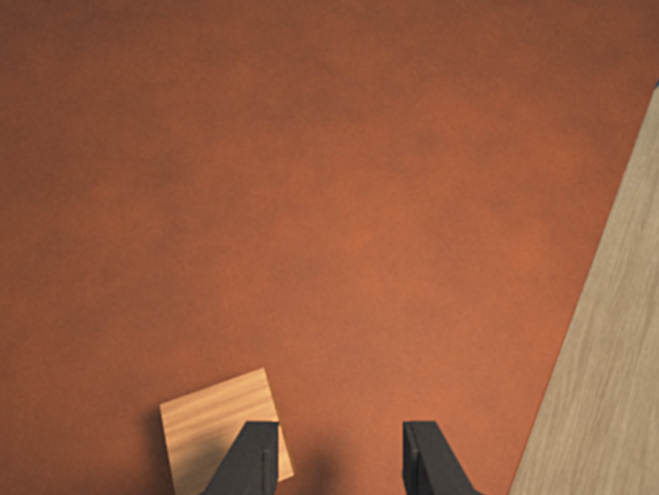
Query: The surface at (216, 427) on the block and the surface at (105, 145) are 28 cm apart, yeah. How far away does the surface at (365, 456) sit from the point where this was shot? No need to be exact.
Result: 30 cm
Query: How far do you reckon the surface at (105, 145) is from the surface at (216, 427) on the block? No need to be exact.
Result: 28 cm
